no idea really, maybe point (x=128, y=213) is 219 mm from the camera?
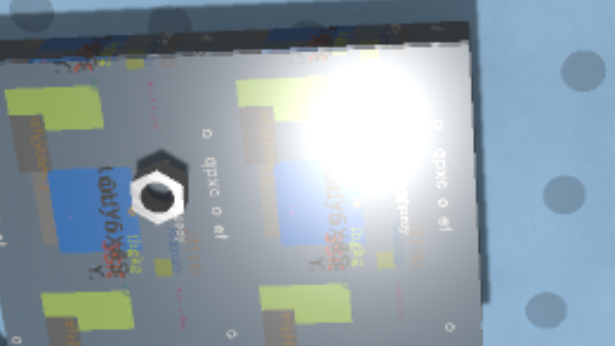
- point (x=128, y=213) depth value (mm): 550
